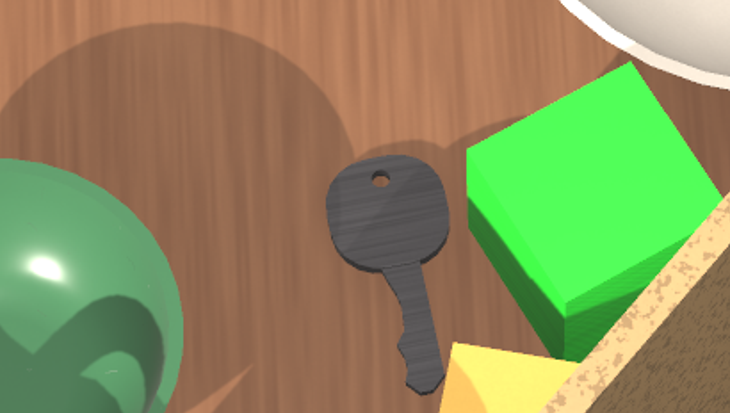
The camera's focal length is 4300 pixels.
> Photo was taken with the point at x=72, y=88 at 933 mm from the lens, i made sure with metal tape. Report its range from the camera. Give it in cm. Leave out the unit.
93.3
